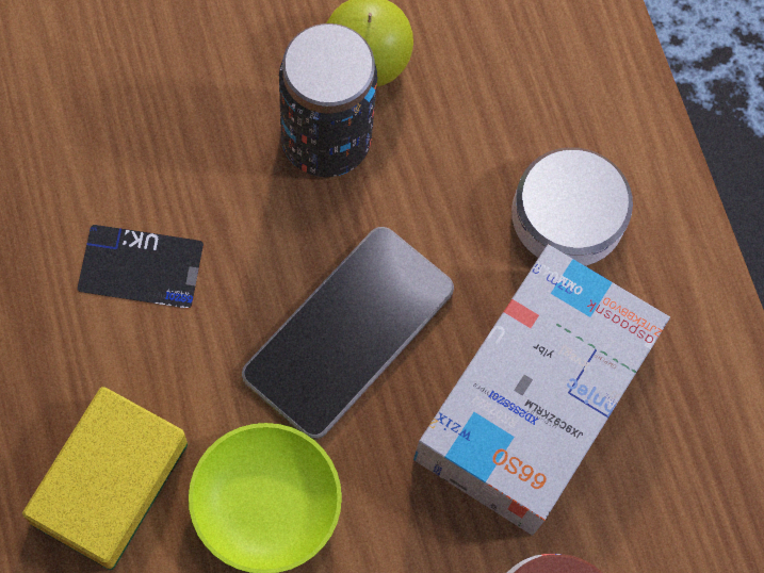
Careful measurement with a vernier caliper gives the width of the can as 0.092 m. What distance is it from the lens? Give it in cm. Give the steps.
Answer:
Real span = 9.2 cm (as stated)
Edge pixels: (515, 194), (631, 215)
Span in pixels = √((631 - 515)² + (215 - 194)²) = 118 px
Focal length ≈ 1540 px
Distance from the camera = focal length · real span / span in pixels = 1540 · 9.2 / 118 = 120.1 cm
